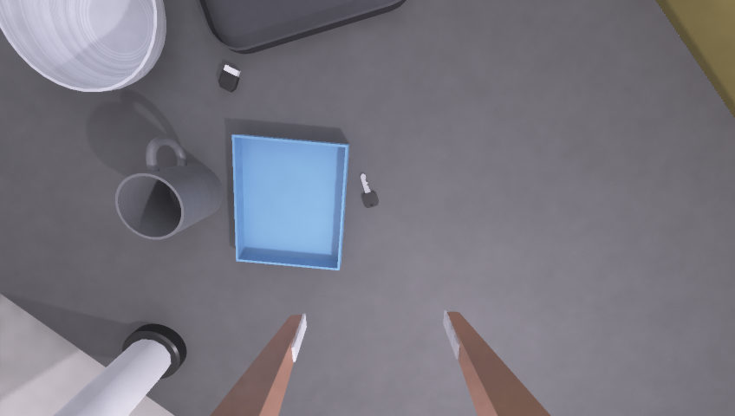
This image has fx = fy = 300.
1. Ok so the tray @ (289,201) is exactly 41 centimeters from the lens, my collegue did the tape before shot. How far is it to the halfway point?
20.5 centimeters
